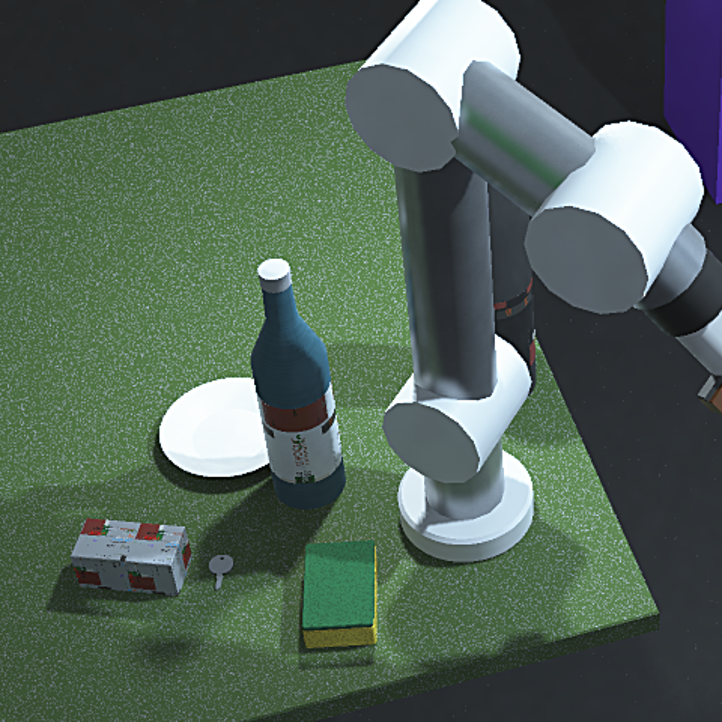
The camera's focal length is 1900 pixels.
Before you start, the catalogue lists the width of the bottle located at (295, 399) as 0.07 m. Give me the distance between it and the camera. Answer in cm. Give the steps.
Physical size = 7.0 cm (from the question)
Endpoints: (257, 390), (329, 377)
Apparent size = √((329 - 257)² + (390 - 377)²) = 73 px
Depth = focal length × physical size / apparent size = 1900 × 7.0 / 73 = 182.2 cm
